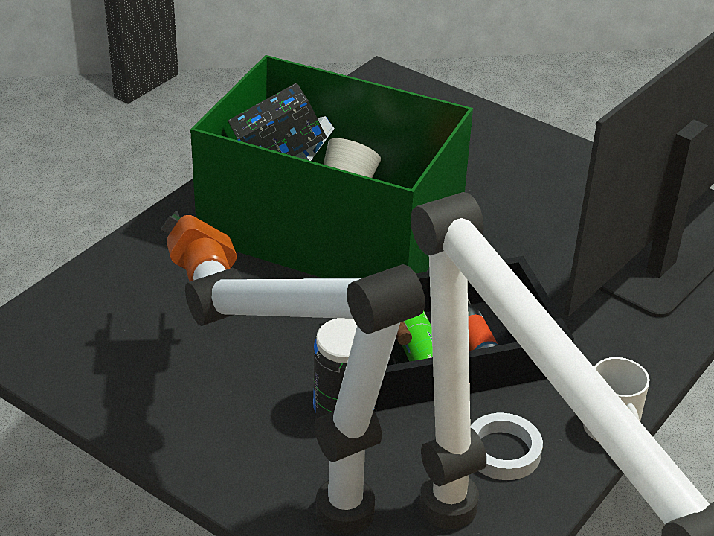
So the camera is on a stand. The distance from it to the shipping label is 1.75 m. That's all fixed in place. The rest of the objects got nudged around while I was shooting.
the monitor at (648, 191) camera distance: 2.01 m
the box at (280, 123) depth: 2.11 m
